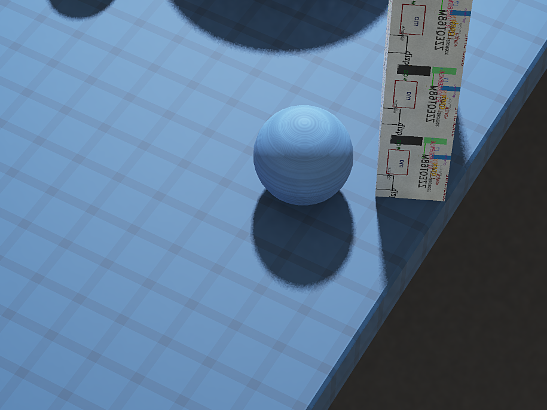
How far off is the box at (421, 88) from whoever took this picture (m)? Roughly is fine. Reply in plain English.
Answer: The depth of the box at (421, 88) is 0.88m.
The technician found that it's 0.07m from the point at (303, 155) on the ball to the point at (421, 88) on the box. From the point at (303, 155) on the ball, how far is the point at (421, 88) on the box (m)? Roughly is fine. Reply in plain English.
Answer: Between the point at (303, 155) on the ball and the point at (421, 88) on the box, the distance is 0.07m.
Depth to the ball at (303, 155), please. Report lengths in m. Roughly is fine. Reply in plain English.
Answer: The ball at (303, 155) sits 0.88m from the camera.
